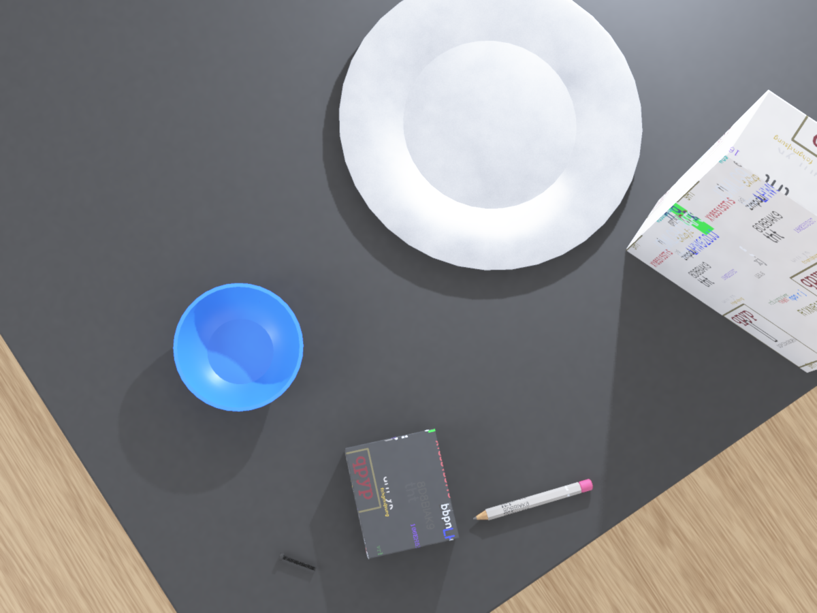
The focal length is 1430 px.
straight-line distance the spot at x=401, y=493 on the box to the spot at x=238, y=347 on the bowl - 185 mm.
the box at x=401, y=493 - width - 76 mm.
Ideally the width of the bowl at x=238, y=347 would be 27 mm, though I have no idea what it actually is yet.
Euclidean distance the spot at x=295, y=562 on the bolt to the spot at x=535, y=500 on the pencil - 205 mm.
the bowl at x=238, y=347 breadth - 105 mm.
